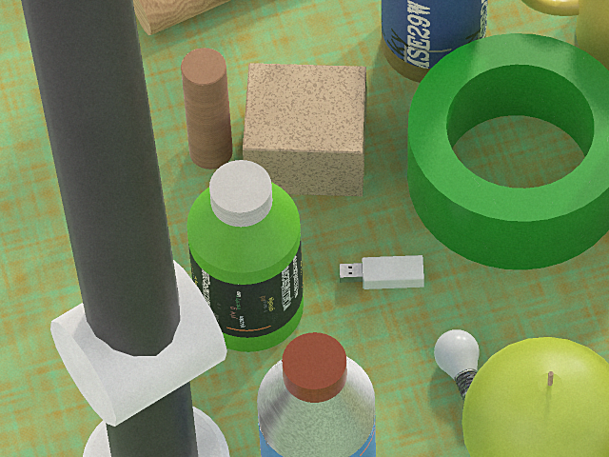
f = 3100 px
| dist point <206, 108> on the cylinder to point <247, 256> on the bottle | 0.11 m |
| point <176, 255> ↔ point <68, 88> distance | 0.4 m |
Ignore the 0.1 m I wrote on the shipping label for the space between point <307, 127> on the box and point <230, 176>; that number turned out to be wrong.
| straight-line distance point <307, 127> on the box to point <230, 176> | 0.11 m |
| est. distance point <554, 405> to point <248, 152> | 0.23 m |
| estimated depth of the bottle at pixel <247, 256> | 1.51 m |
